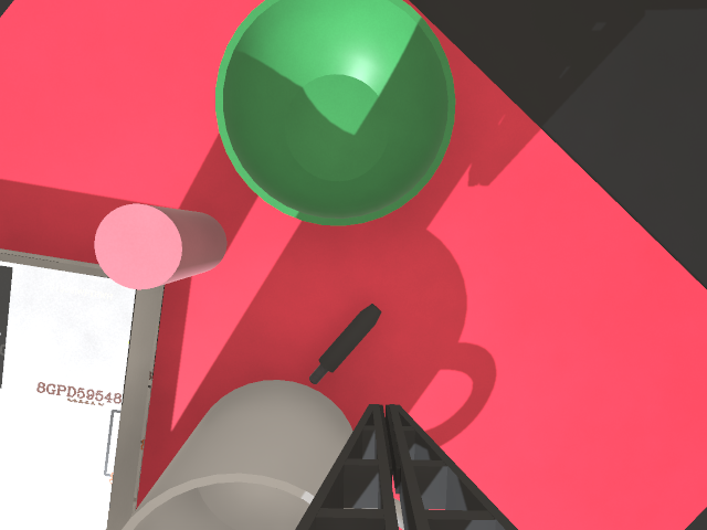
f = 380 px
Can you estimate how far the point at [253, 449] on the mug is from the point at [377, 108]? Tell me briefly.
About 158 mm.
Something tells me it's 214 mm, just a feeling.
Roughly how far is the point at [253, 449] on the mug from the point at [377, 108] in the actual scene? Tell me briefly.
They're about 158 mm apart.
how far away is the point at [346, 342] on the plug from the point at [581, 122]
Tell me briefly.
Roughly 165 mm.
